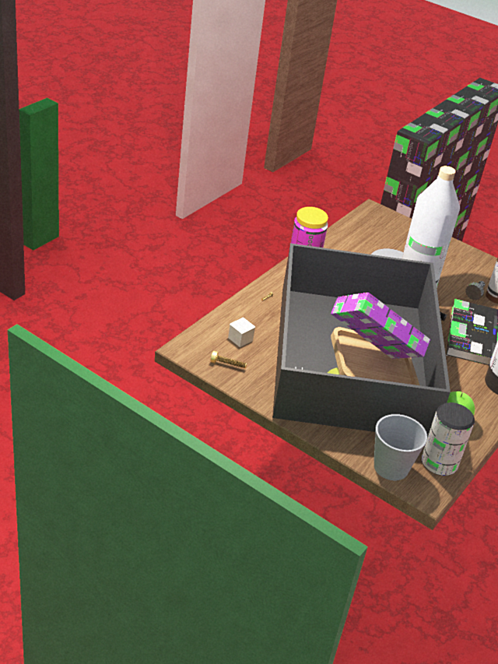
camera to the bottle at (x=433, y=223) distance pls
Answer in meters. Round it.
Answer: 2 m
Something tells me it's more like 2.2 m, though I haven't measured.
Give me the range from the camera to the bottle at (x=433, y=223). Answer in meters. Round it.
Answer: 2 m
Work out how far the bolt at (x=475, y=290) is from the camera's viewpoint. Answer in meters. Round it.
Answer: 2.1 m
